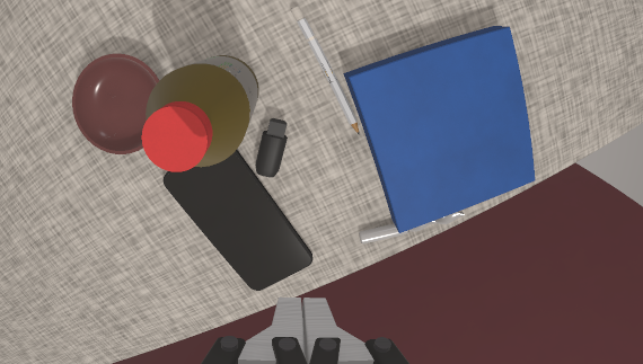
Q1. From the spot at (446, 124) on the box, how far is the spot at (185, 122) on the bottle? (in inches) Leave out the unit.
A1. 8.2

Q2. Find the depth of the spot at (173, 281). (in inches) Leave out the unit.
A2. 13.9

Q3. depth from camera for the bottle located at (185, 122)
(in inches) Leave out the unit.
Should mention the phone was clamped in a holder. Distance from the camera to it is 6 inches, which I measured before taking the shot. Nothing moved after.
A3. 6

